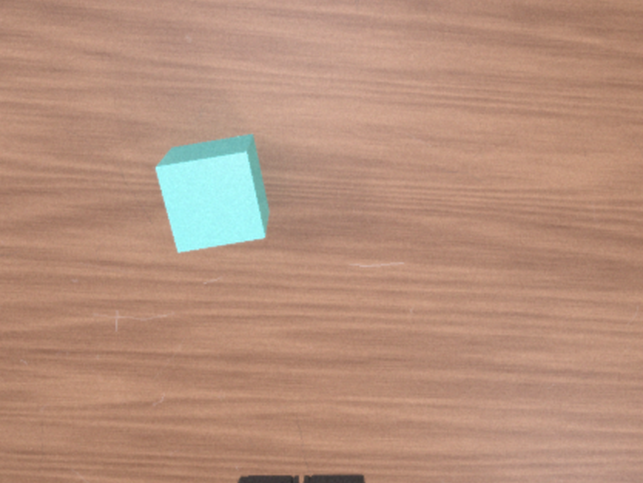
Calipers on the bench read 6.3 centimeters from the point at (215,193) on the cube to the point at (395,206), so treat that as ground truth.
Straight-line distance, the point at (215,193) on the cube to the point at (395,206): 6.3 centimeters.
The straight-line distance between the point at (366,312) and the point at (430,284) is 2.5 centimeters.
